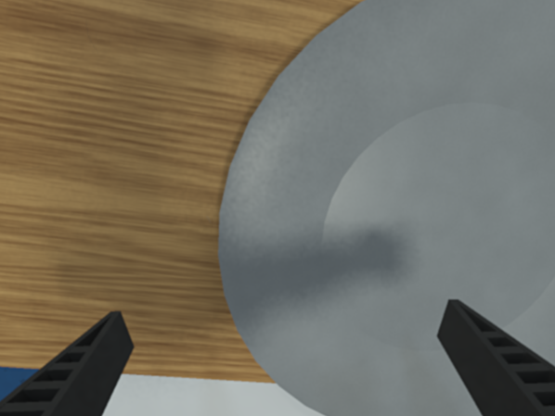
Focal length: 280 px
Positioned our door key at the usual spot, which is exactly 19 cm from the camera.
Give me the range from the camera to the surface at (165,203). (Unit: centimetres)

14.4 cm

